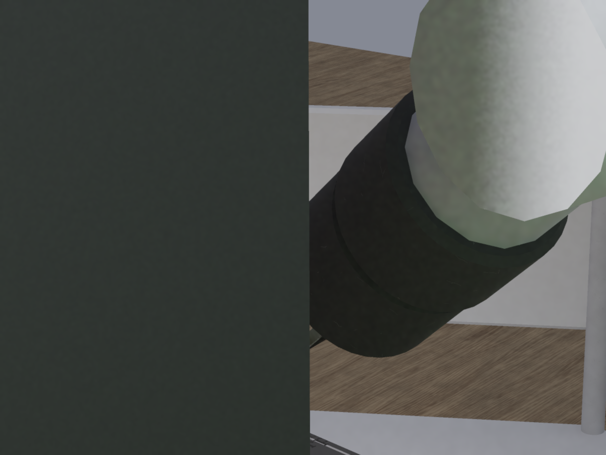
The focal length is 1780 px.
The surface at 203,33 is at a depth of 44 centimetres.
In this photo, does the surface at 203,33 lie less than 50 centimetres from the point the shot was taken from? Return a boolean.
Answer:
true
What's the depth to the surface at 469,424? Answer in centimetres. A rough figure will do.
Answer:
254
